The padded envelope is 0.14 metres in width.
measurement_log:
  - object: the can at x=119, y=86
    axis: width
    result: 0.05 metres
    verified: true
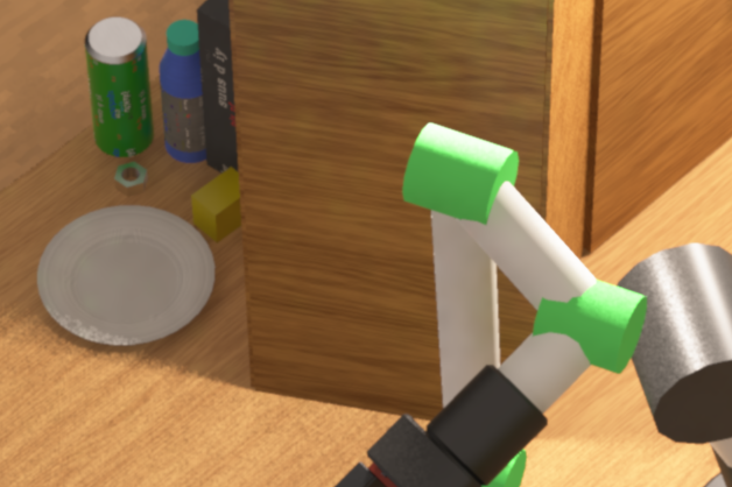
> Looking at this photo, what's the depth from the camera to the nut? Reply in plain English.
Depth: 3.39 metres.
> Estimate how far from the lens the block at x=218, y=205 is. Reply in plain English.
It's 3.32 metres away.
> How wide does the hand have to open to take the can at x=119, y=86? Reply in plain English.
It's 0.05 metres.
